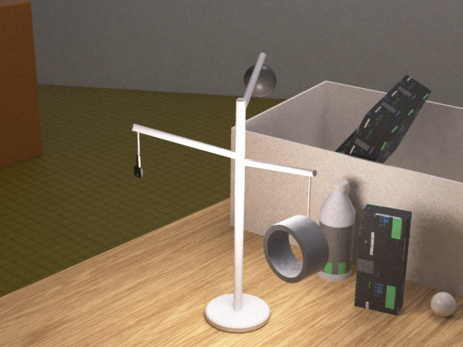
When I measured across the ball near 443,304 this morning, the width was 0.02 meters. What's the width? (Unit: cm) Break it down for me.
Physical span: about 2.0 cm (from the question)
So the width is 2.0 cm.
